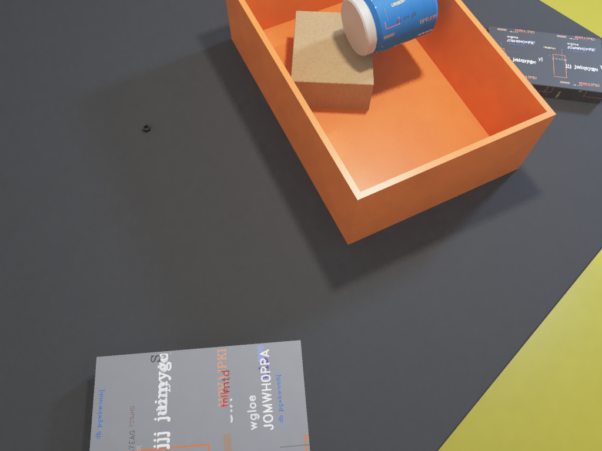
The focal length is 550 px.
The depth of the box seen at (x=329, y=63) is 742 millimetres.
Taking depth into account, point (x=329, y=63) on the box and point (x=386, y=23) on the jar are 95 millimetres apart.
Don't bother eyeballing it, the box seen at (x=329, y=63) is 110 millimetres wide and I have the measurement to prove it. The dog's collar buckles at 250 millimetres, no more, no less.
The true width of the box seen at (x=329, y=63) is 110 millimetres.
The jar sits 688 millimetres from the camera.
